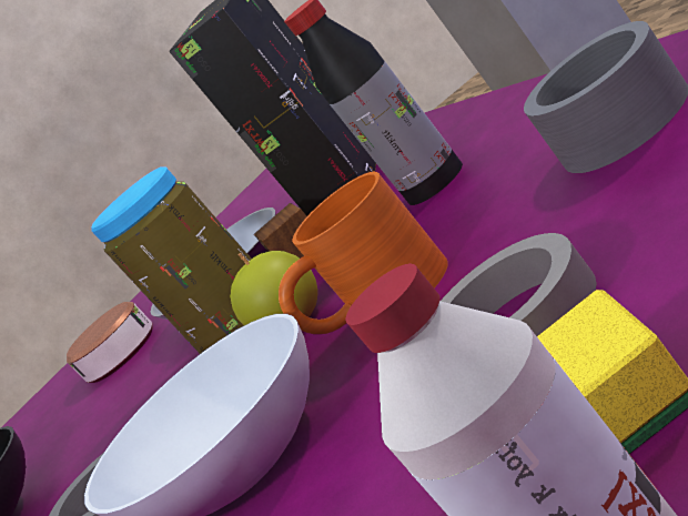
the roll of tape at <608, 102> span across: 3.6 inches
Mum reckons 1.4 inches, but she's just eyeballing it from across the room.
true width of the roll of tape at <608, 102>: 3.6 inches
